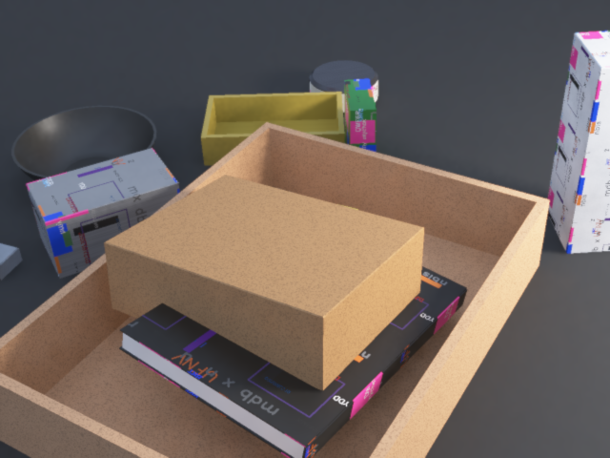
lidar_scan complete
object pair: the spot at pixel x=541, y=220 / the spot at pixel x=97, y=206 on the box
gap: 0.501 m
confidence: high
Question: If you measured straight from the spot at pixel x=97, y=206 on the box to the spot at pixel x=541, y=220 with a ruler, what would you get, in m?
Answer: 0.501

